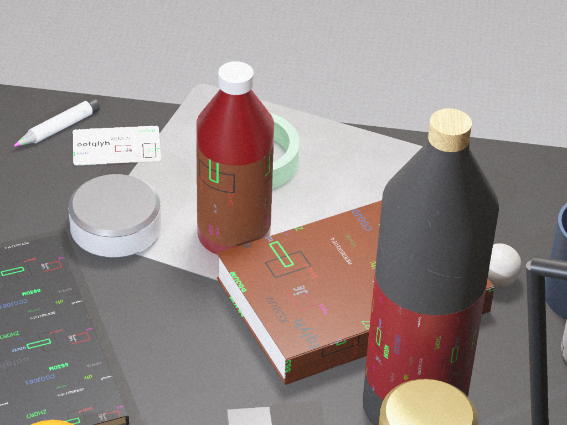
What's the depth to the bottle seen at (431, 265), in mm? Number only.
1189
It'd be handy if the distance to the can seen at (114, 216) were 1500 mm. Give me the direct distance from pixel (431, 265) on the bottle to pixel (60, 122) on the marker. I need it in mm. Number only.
544
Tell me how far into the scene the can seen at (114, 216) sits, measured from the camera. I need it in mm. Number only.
1468
